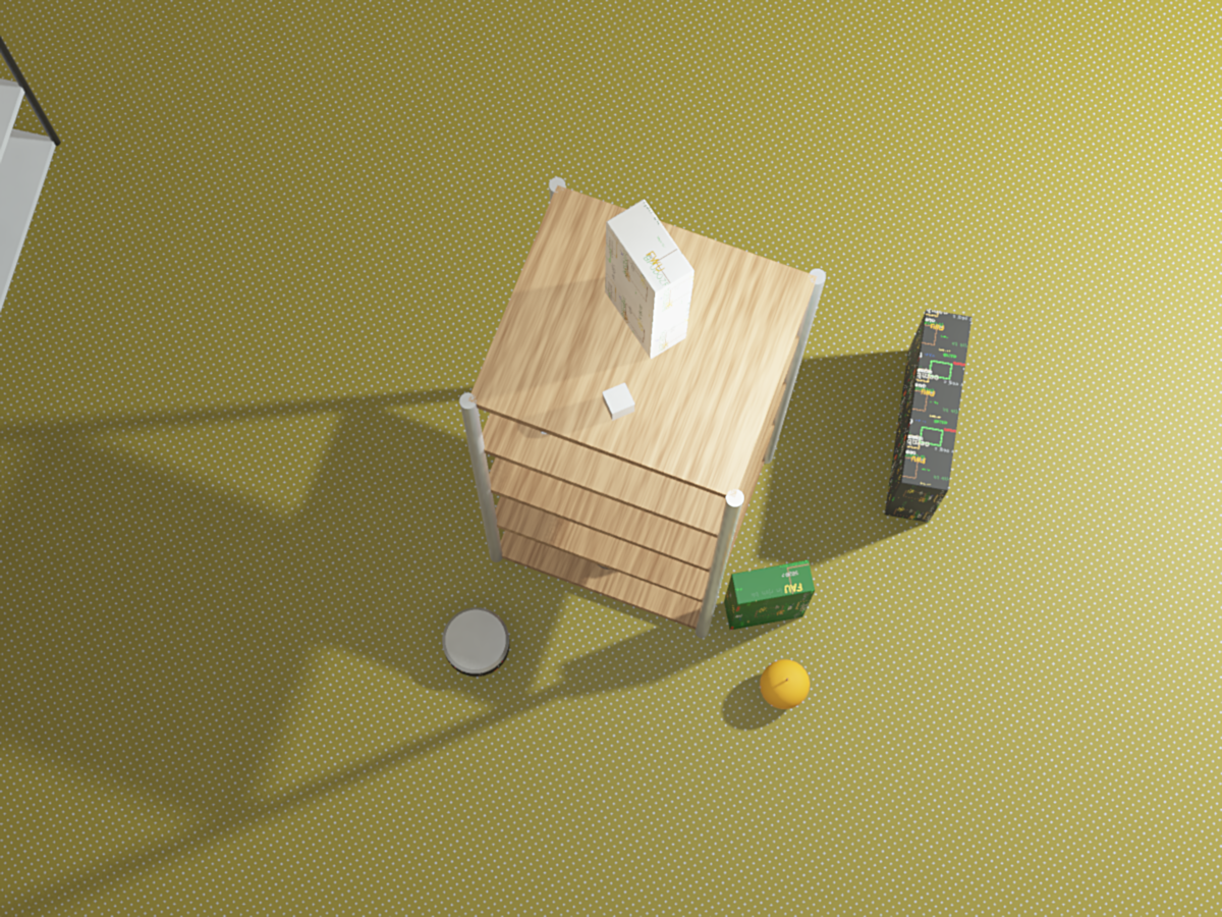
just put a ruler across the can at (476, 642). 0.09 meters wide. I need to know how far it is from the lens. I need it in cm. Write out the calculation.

True span = 9.0 cm (your figure)
Endpoints: (442, 641), (509, 641)
Span in the image = 509 - 442 = 67 px
Focal length ~ 2140 px
Distance from the camera = focal length * true span / span in the image = 2140 * 9.0 / 67 = 287.5 cm
